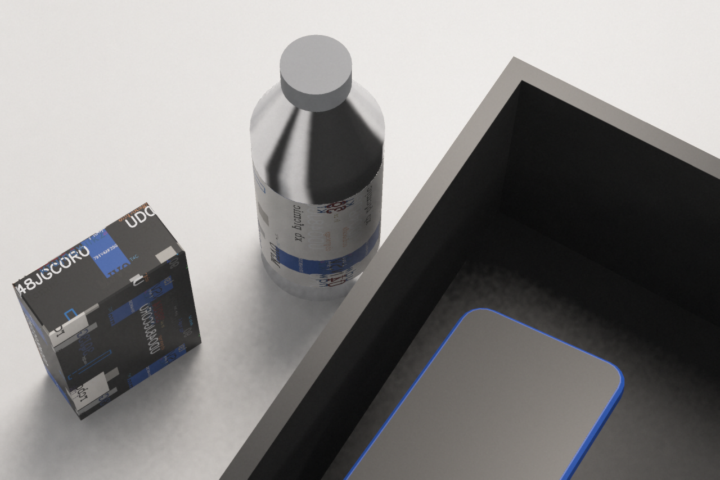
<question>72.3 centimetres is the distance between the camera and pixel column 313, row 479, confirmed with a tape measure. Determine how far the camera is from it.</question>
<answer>72.3 centimetres.</answer>
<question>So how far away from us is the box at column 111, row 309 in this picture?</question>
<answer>Around 68.9 centimetres.</answer>
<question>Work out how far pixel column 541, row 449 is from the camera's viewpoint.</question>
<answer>Around 64.6 centimetres.</answer>
